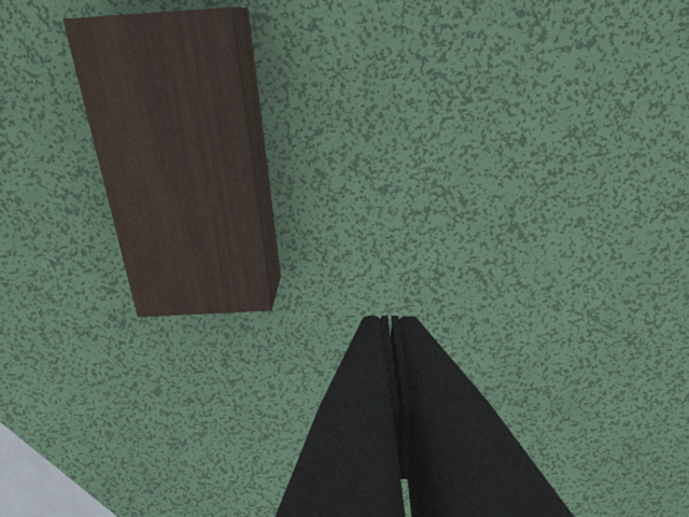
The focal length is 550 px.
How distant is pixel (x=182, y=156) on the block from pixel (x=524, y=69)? 11.3 cm
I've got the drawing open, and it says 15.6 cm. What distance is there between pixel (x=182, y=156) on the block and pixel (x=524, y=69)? 15.6 cm
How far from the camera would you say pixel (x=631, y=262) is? 28.7 cm
